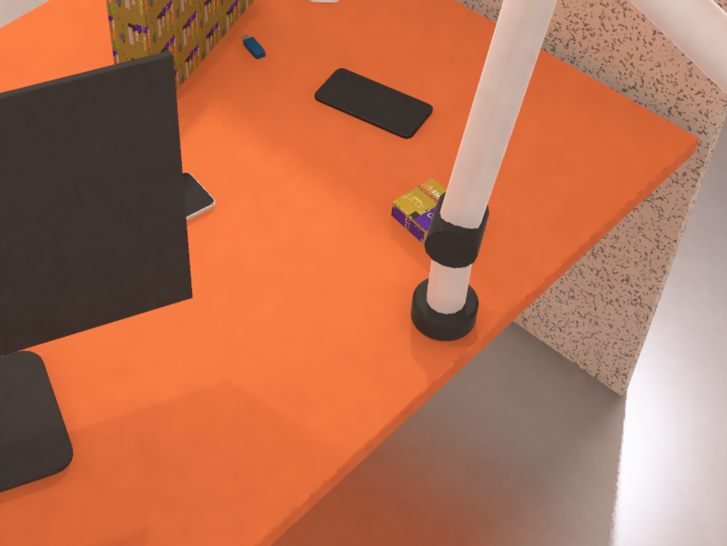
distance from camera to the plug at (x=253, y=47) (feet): 5.9
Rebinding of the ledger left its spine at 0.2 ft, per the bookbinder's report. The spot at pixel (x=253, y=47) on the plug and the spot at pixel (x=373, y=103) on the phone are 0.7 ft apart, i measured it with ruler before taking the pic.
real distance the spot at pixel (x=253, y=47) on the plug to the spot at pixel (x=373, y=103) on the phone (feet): 0.7
